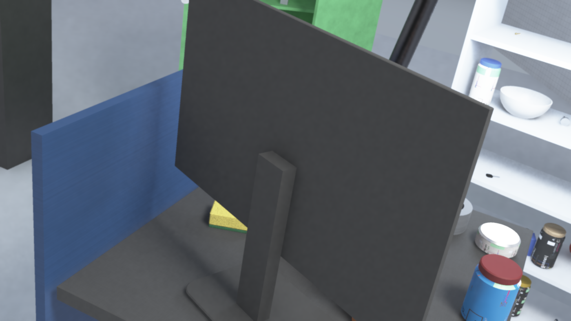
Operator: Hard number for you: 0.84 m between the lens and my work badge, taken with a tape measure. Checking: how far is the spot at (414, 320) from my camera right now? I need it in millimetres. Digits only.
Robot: 780
